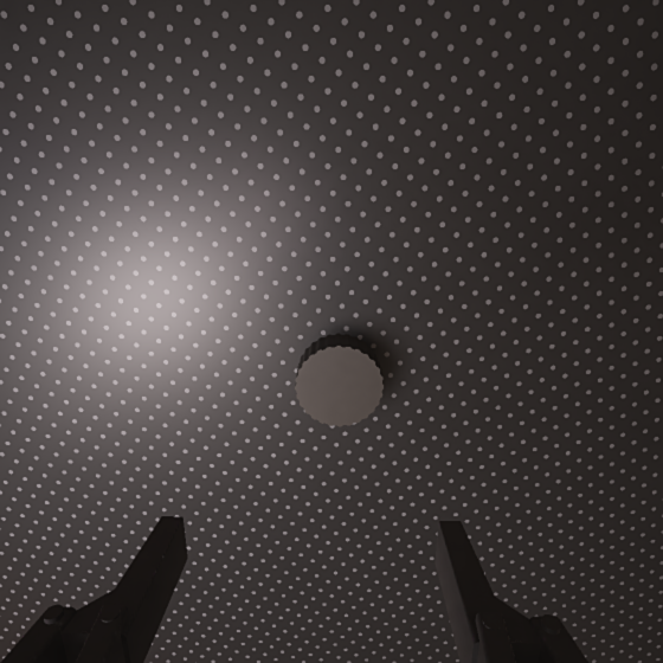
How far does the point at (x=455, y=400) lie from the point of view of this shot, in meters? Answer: 0.309 m
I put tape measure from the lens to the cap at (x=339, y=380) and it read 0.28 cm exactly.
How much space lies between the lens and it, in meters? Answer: It looks closer to 0.28 m, so I'd double-check that 0.28 cm.
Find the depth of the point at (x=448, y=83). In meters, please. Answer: 0.248 m
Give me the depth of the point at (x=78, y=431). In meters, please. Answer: 0.318 m
